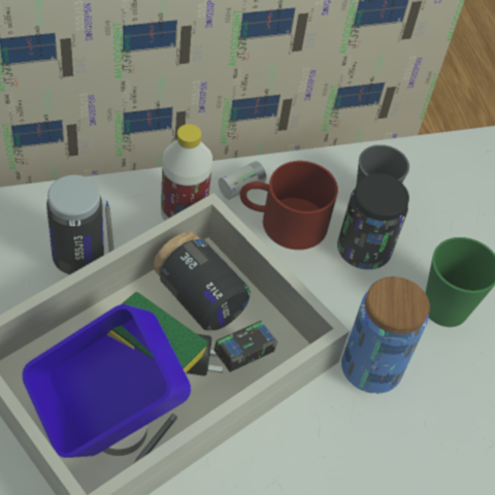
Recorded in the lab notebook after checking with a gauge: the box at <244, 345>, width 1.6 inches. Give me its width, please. 1.6 inches
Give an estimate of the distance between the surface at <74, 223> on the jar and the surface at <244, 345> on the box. ~10.1 inches
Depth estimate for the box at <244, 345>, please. ~45.7 inches
